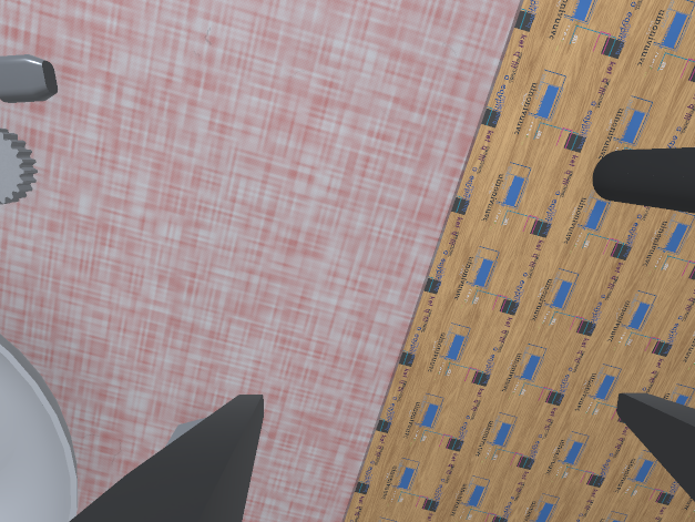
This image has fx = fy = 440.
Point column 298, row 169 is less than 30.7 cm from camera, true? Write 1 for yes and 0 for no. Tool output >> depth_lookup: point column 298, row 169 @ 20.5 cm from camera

1

